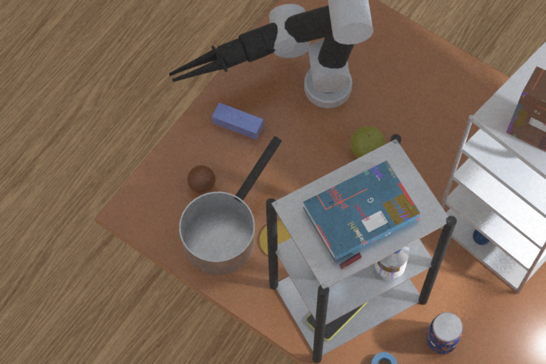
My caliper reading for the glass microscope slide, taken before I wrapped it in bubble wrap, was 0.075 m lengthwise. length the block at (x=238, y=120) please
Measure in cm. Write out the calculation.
Depth: about 266.6 cm
Opposite edges: (214, 112), (261, 129)
Size in the image = sqrt((261 - 214)^2 + (129 - 112)^2) = 50 px
Focal length: about 1110 px
Physical size = depth * size in the image / focal length = 266.6 * 50 / 1110 = 12.0 cm
